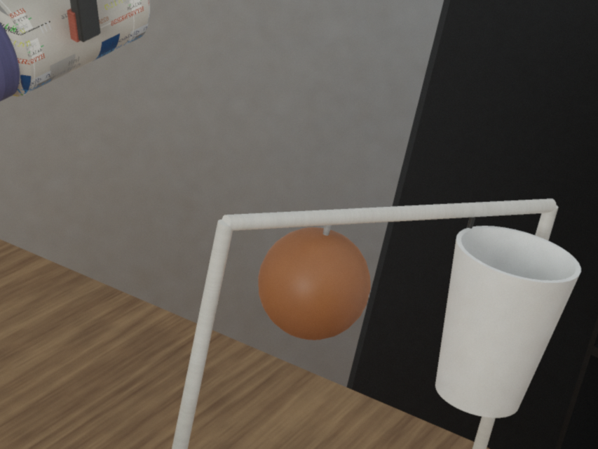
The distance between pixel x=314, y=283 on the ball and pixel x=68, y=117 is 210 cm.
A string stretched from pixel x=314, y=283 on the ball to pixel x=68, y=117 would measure 210 cm.
